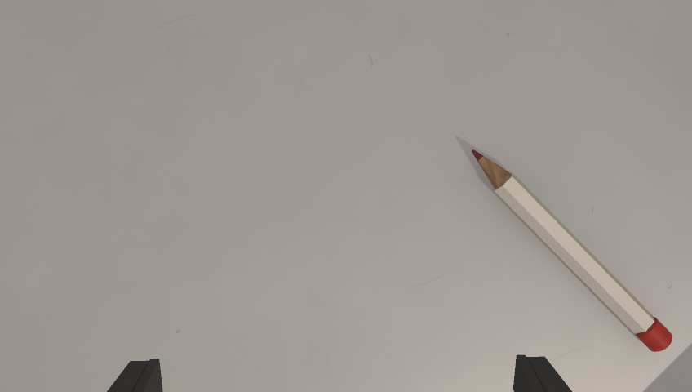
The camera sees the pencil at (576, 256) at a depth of 24.3 cm.
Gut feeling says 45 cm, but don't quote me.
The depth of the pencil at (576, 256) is 24.3 cm.
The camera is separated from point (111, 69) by 24.2 cm.
